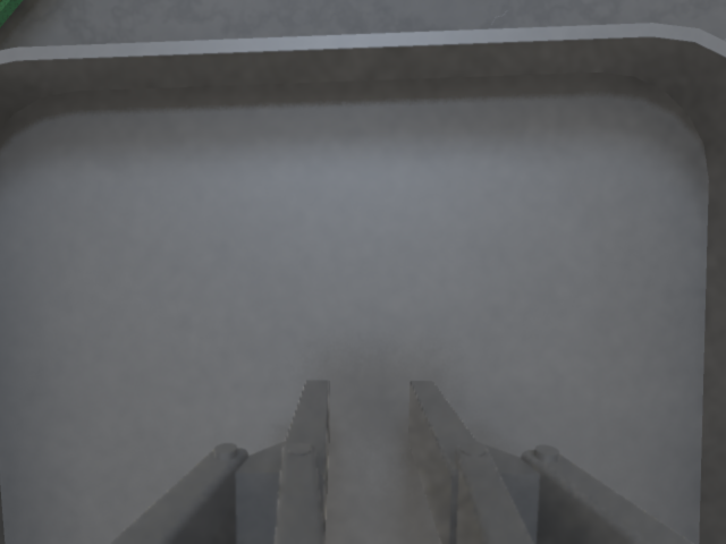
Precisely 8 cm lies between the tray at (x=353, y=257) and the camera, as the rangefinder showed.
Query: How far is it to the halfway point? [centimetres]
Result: 4 cm
